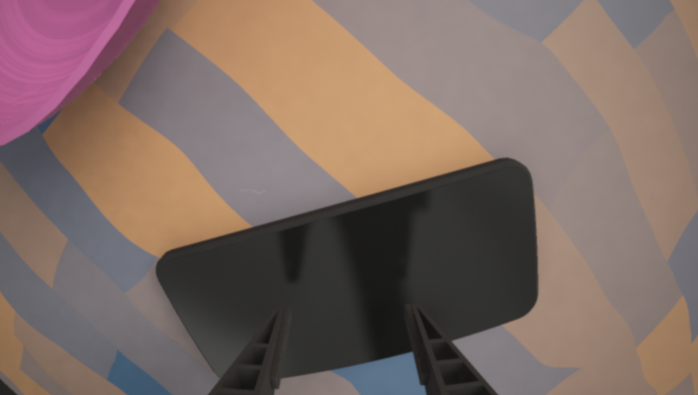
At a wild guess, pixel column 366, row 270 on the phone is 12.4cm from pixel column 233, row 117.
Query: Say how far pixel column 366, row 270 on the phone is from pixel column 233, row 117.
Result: approximately 7.6cm
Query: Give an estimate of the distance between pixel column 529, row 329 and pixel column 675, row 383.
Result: approximately 23.3cm
